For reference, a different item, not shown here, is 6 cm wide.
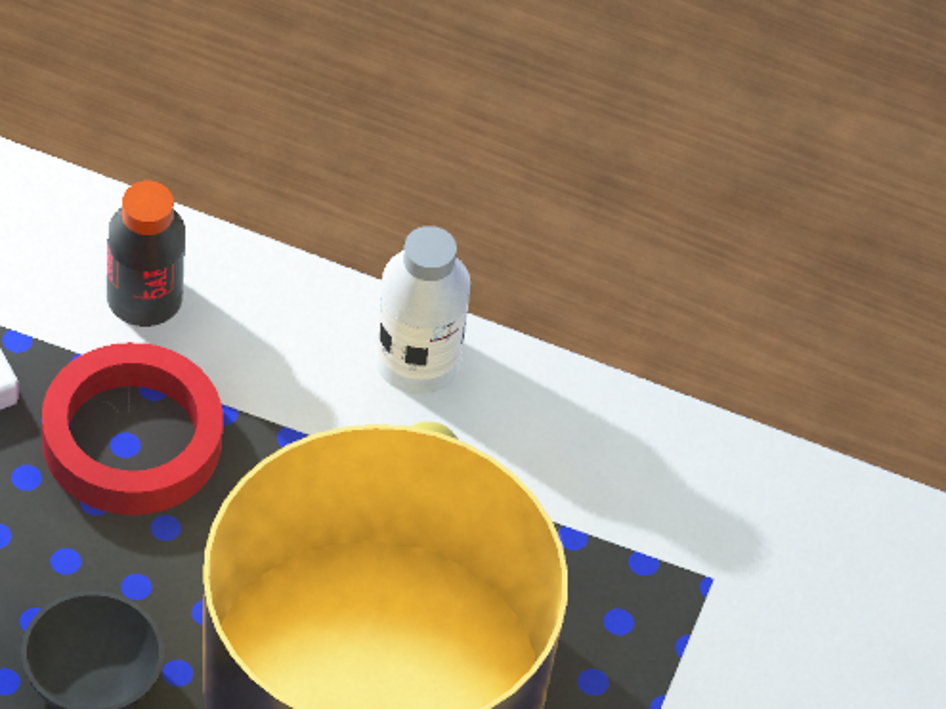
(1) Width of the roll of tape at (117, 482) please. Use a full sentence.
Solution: The span of the roll of tape at (117, 482) from edge to edge is 10 cm.
